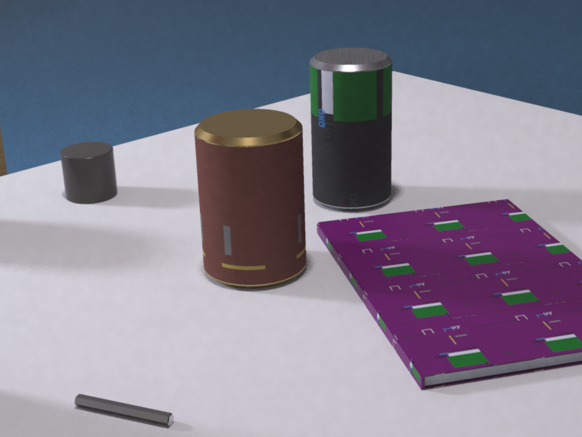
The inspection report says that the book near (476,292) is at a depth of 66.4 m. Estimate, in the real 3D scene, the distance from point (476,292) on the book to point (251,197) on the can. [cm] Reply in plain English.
Approximately 16.2 cm.
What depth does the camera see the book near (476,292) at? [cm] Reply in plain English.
66.4 m can't be right. It looks like about 66.4 cm.
